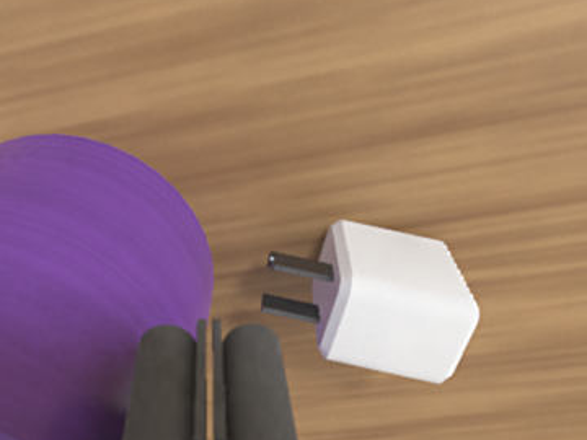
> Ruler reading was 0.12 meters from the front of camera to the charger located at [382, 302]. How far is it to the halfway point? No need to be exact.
0.06 meters
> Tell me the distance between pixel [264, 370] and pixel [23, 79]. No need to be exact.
about 0.1 meters
